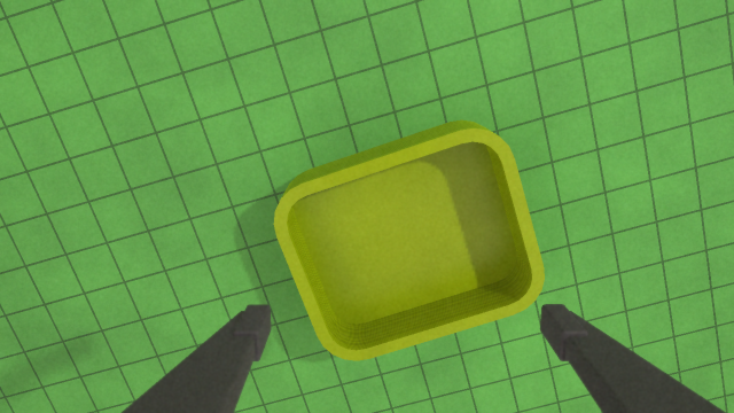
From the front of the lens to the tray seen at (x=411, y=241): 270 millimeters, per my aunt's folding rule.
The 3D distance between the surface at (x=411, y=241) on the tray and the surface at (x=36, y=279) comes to 191 millimeters.
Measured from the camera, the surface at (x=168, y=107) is 254 millimeters away.
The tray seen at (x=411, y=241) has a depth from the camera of 270 millimeters.
